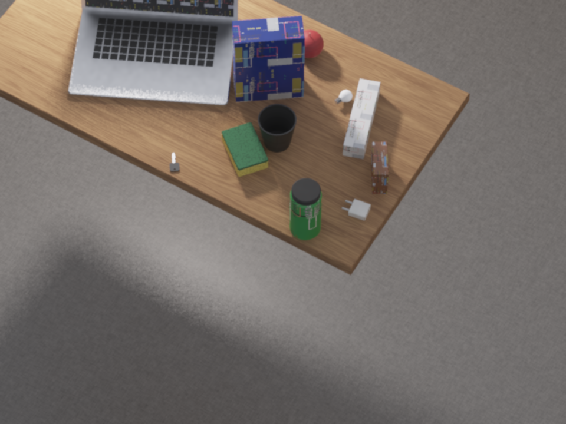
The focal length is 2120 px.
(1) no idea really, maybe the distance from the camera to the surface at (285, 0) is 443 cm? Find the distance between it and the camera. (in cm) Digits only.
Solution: 590
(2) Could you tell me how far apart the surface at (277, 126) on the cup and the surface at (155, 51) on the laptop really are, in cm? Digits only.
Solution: 33
